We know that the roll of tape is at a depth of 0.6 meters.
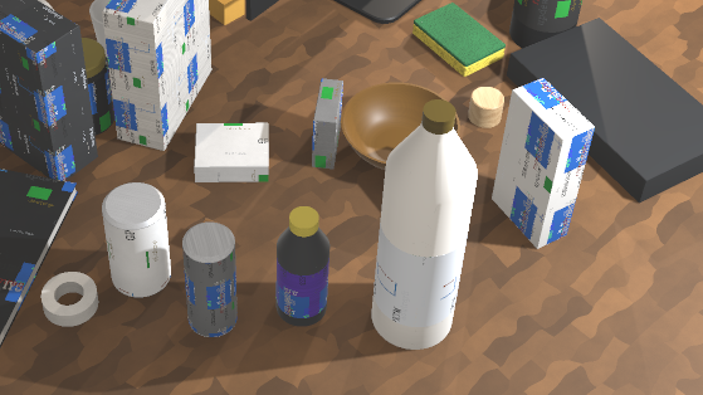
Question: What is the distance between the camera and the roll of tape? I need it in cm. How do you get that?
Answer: Depth: about 60.0 cm (given)
Answer: 60.0 cm
